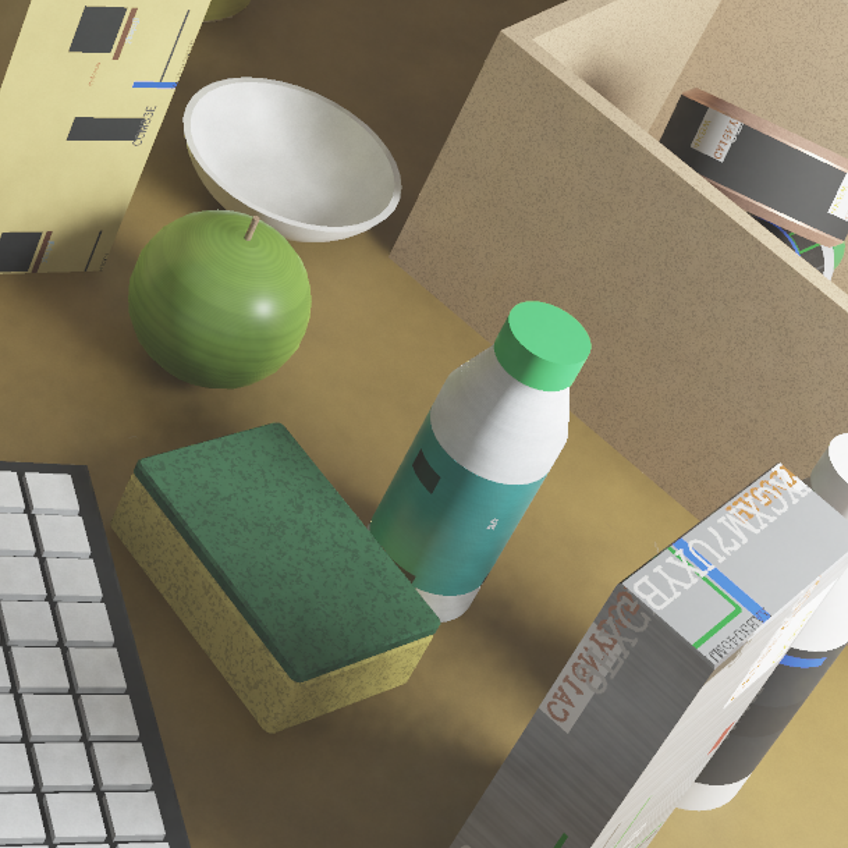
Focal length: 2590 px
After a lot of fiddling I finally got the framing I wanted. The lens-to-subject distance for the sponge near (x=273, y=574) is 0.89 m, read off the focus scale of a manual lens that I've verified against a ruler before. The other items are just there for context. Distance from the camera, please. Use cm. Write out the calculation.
Depth = 89.0 cm (your figure)
So the depth is 89.0 cm.
